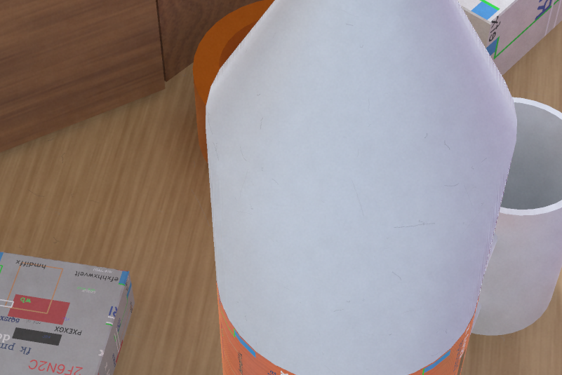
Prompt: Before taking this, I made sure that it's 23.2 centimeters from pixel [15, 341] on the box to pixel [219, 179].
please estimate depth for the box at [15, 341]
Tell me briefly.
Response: The camera sees the box at [15, 341] at a depth of 53.6 centimeters.

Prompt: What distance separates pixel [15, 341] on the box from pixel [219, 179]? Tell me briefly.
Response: Straight-line distance, pixel [15, 341] on the box to pixel [219, 179]: 23.2 centimeters.

